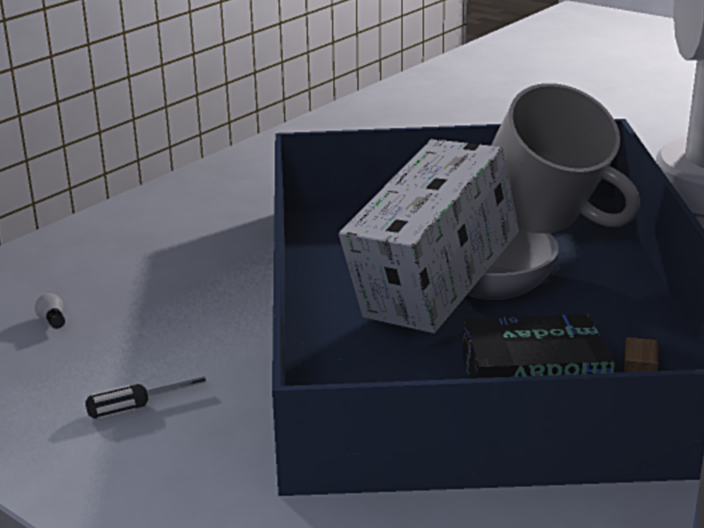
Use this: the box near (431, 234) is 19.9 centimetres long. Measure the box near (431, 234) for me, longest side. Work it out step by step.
Physical span = 19.9 cm (given)
So the length is 19.9 cm.
